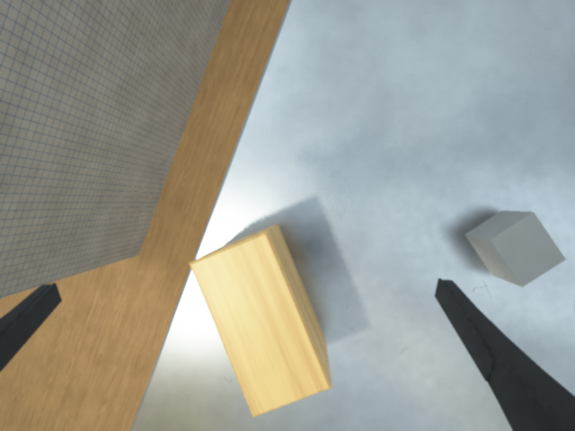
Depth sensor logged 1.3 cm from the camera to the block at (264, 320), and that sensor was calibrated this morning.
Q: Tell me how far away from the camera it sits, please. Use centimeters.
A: I think there's been a mix-up: it looks like 18.5 cm, not 1.3 cm.
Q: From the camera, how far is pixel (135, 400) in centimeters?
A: It's about 99.2 cm away.
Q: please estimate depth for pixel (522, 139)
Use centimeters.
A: Looks like 24 cm.
